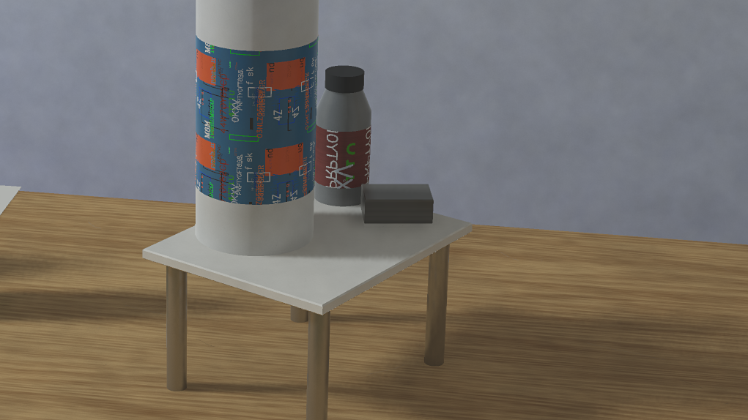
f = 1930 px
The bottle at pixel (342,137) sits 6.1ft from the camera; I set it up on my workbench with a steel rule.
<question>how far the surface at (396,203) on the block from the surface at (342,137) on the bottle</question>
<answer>approximately 0.3ft</answer>
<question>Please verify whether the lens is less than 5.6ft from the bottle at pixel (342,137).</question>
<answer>no</answer>
